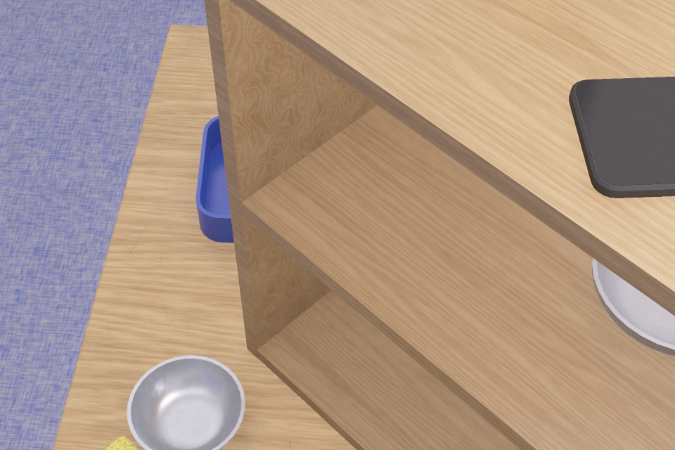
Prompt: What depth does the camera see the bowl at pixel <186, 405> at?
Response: 0.845m.

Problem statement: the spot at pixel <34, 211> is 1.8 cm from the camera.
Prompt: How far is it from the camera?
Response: I think there's been a mix-up: it looks like 1.8m, not 1.8 cm.

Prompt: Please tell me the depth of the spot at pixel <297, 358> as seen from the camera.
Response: 0.862m.

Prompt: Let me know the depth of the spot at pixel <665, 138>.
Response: 0.468m.

